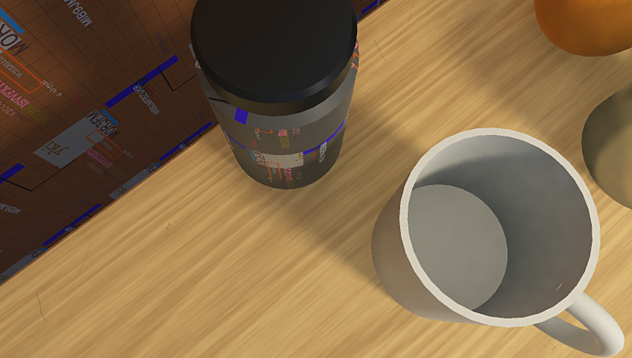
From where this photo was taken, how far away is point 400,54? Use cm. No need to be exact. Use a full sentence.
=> Point 400,54 is at a depth of 29 cm.
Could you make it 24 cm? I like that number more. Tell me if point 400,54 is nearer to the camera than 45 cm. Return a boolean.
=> true
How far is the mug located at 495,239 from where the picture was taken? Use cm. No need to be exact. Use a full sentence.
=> The scene depth at the mug located at 495,239 is 26 cm.
